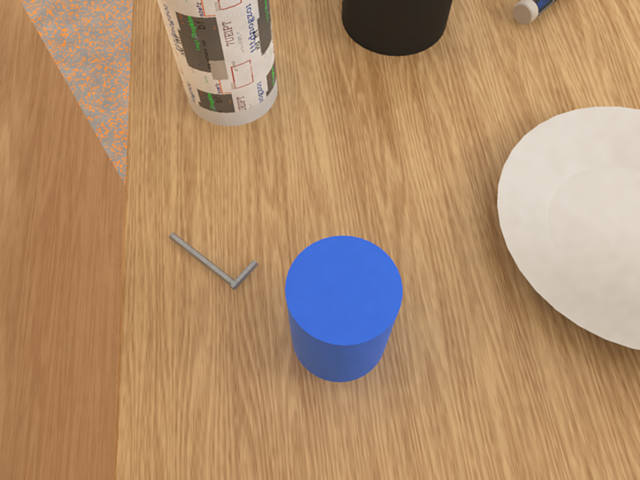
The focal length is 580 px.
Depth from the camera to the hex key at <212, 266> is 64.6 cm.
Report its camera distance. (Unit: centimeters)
64.6 cm.

